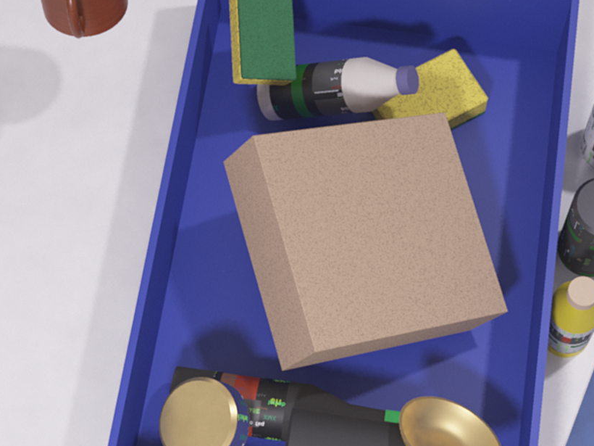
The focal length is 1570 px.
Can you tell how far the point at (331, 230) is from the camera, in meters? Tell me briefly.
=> Around 1.52m.
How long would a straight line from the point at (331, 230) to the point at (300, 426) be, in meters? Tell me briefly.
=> Close to 0.19m.
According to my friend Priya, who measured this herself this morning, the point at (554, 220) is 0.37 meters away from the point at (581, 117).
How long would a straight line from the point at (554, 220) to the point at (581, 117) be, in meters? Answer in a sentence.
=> It comes to 0.37m.
